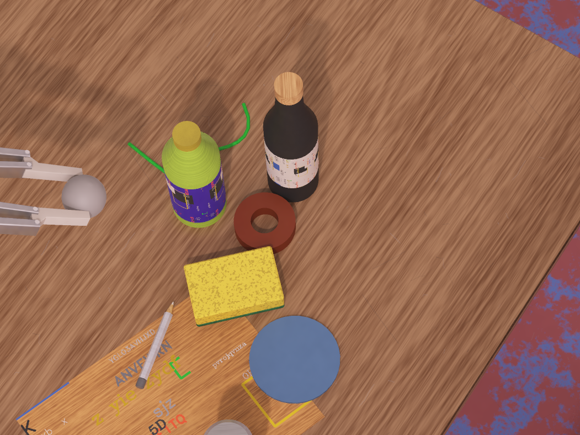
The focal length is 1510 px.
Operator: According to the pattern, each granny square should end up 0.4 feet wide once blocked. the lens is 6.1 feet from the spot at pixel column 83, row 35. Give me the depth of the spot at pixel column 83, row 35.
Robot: The depth is 6.1 feet.
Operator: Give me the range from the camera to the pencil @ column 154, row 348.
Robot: It's 5.5 feet away.
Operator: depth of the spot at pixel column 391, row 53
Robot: It's 6 feet away.
